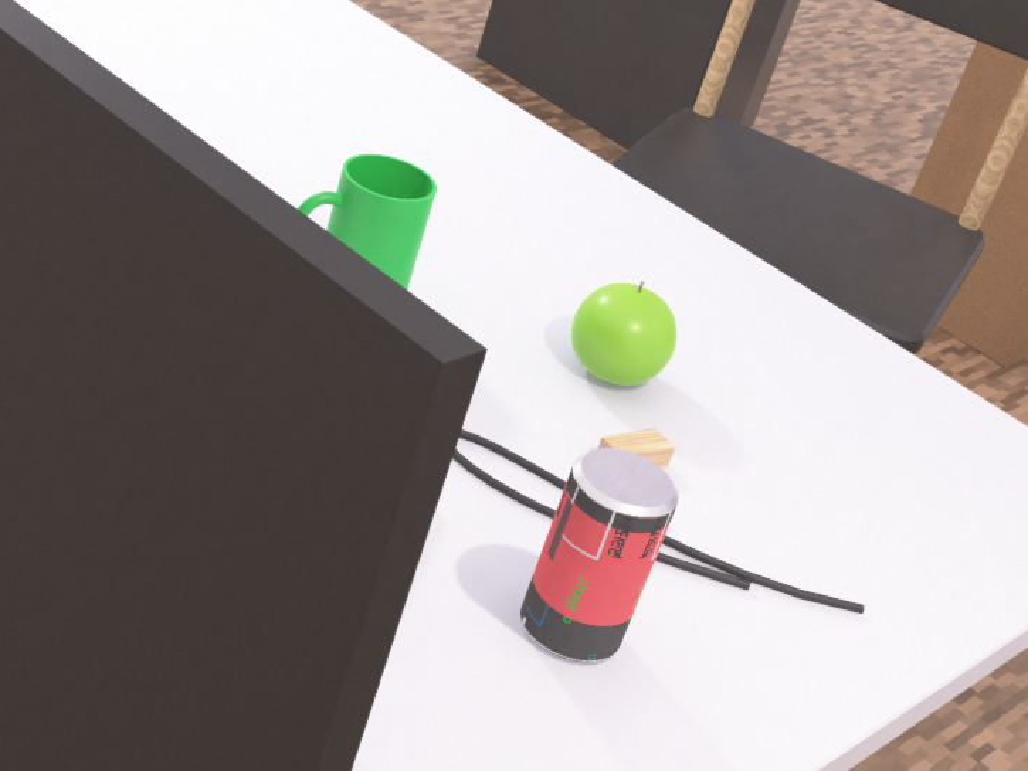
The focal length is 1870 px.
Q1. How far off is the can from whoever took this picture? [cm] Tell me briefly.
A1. Seen from the camera, the can lies at a depth of 111 cm.

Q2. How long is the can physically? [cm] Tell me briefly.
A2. The true length of the can, not its pixel size, is 13.4 cm.

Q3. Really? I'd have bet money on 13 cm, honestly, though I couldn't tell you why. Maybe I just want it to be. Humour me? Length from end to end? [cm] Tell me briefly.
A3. The span of the can along its longest direction is 13.4 cm.

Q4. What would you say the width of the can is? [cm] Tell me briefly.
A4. For the can, the width is 6.4 cm.

